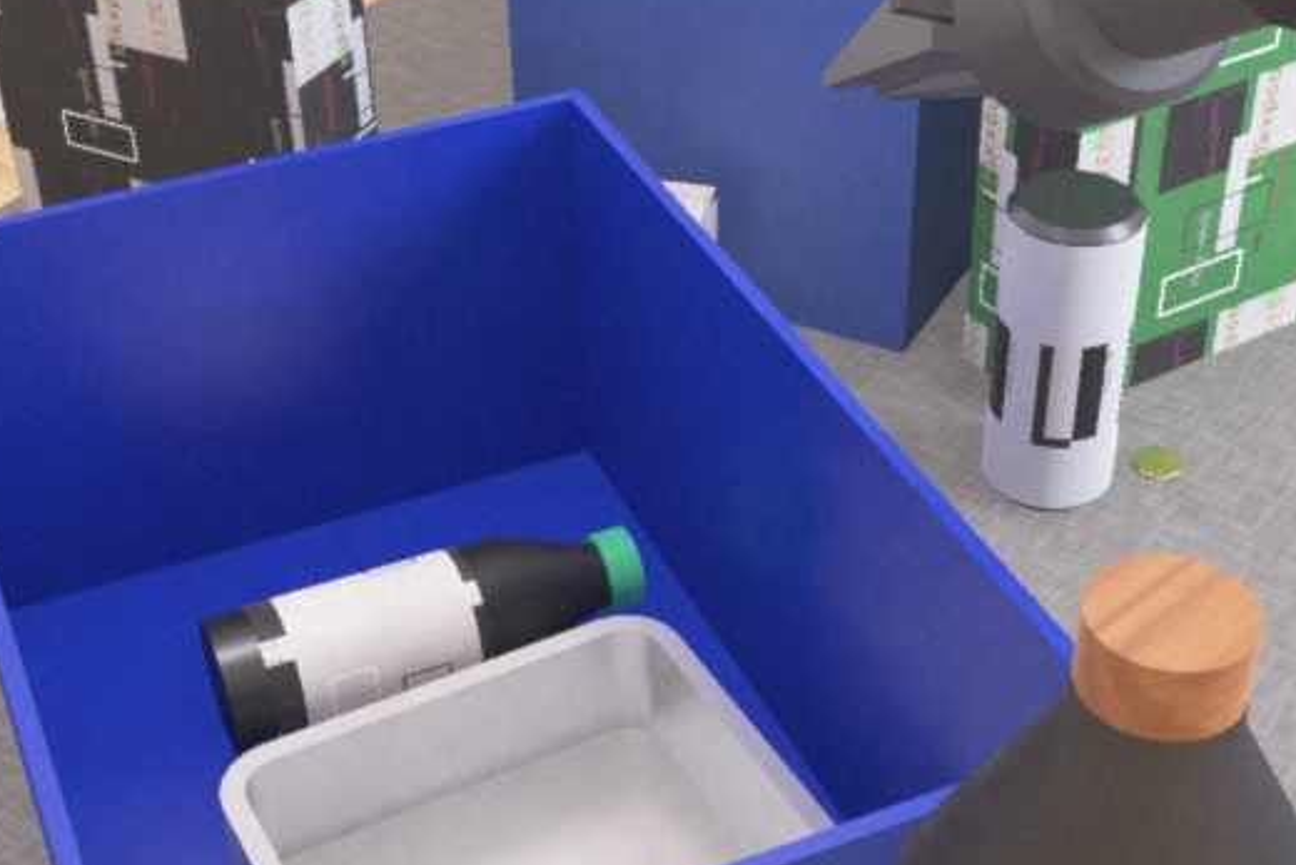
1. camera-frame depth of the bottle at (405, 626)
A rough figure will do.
The bottle at (405, 626) sits about 0.76 meters away.
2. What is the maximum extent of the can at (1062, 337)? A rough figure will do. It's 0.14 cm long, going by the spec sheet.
It looks closer to 0.14 meters, so I'd double-check that 0.14 cm.
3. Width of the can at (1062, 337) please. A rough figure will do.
It measures about 0.05 meters.
